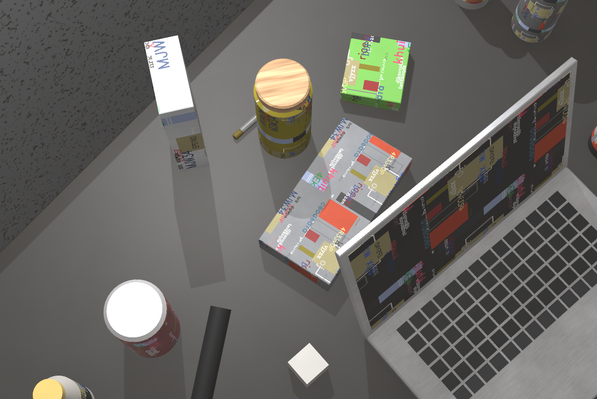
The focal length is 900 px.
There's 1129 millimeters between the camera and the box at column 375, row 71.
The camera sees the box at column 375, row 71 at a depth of 1129 millimeters.
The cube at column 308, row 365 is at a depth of 1007 millimeters.
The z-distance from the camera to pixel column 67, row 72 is 1440 millimeters.
